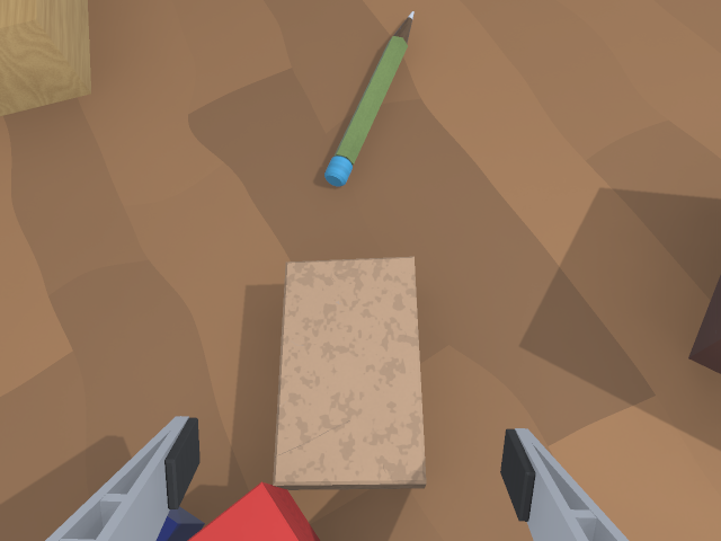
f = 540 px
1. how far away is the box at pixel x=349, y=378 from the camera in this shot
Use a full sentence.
The distance from the camera to the box at pixel x=349, y=378 is 14.4 cm.
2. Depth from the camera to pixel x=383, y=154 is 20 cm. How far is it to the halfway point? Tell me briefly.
It works out to 10 cm.
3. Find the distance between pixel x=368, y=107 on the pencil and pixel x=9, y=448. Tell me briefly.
Pixel x=368, y=107 on the pencil and pixel x=9, y=448 are 16.2 cm apart.
